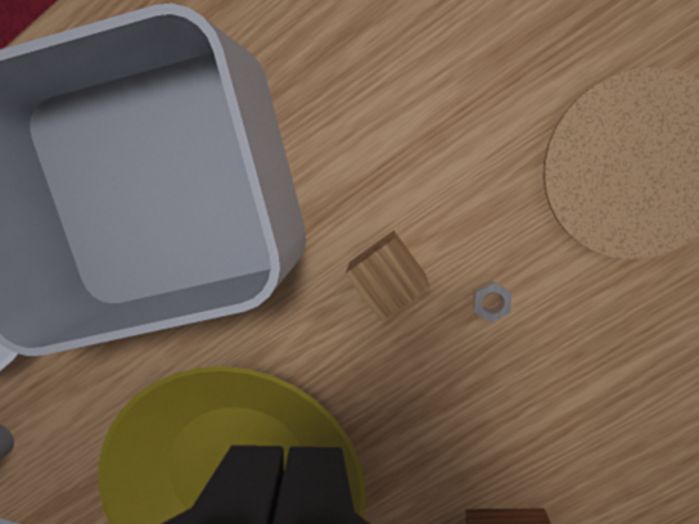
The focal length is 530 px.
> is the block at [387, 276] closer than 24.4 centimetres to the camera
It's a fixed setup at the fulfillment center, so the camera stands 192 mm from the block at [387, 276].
Yes.
